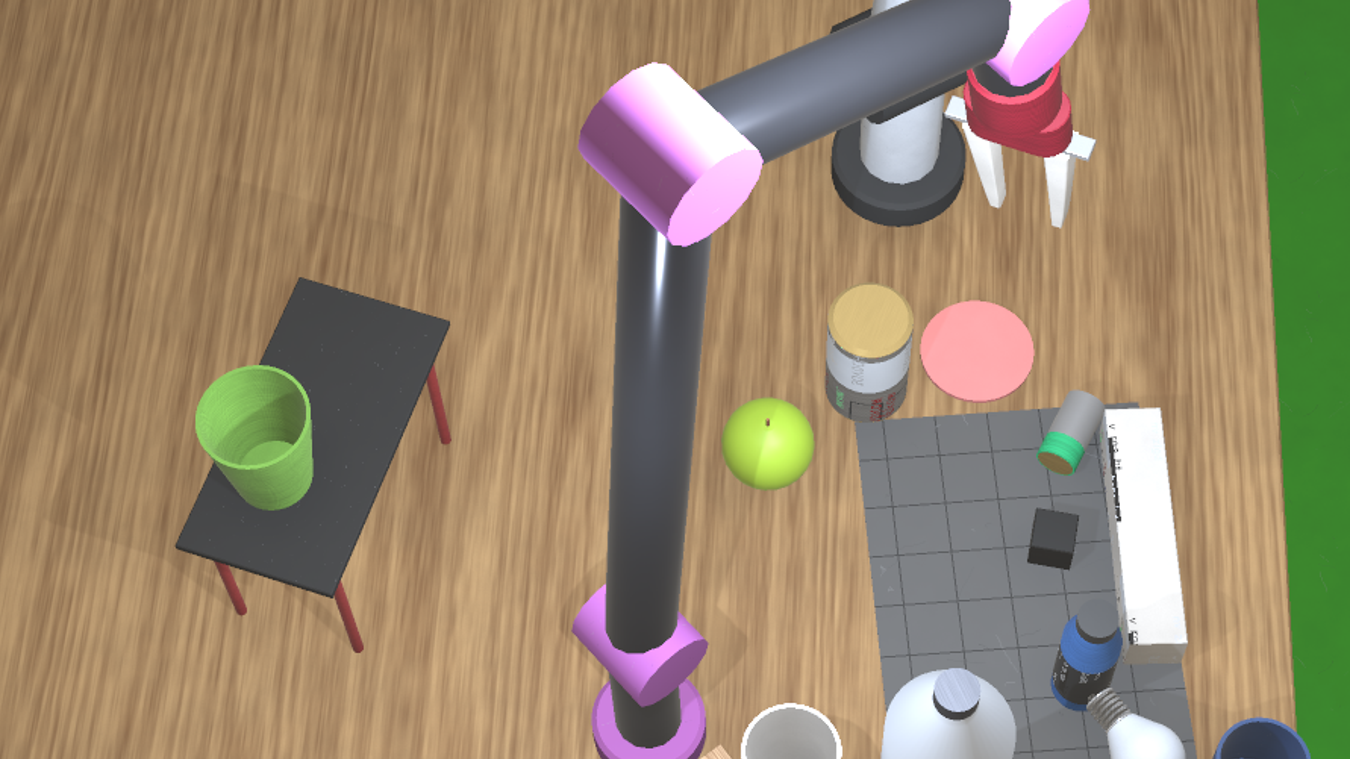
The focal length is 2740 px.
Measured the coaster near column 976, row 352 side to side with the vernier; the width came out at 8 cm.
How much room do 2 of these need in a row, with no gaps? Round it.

16 cm

